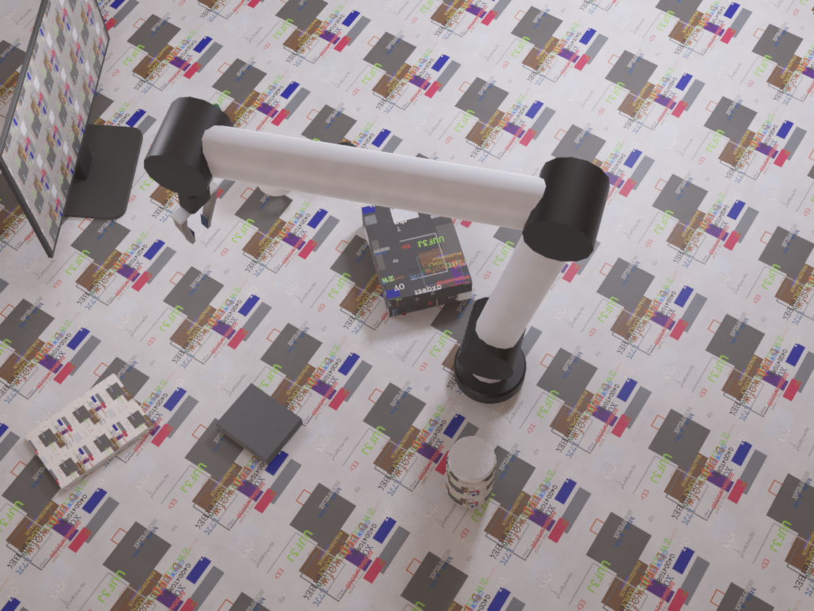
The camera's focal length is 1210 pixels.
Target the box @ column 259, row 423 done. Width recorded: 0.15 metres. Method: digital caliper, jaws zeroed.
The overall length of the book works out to 0.23 metres.
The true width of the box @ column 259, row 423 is 0.15 metres.
